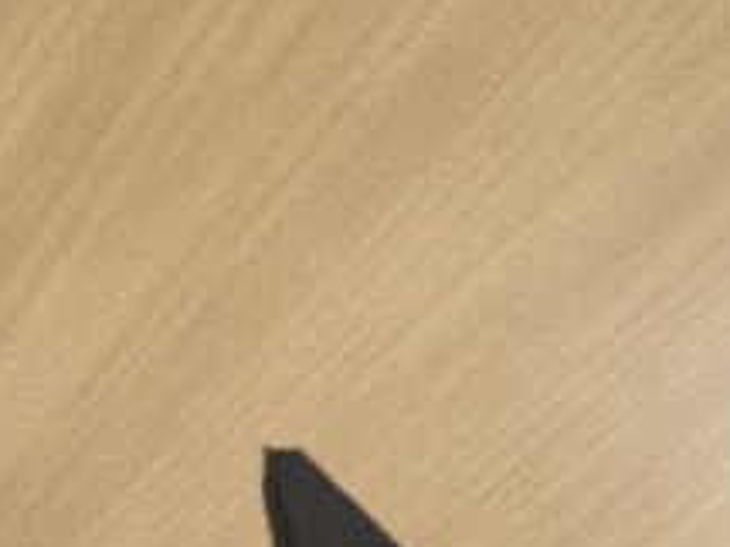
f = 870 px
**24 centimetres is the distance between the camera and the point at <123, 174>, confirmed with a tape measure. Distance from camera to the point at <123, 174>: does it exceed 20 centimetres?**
yes

